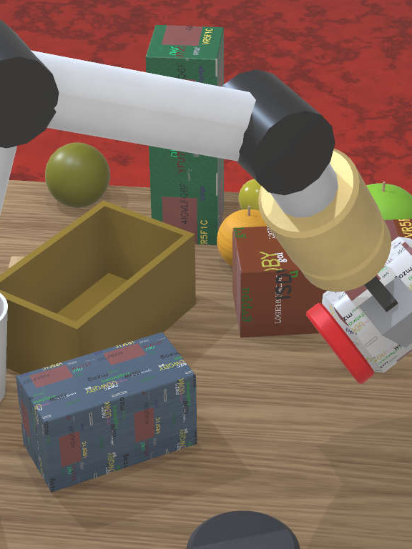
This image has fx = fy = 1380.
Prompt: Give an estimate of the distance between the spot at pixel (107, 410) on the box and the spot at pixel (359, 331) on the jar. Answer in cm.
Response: 20.6 cm.

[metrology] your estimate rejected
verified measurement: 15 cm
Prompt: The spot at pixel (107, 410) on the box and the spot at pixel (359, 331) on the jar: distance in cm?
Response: 15 cm.

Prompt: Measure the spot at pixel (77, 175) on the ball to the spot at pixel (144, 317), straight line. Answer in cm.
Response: 16.8 cm.

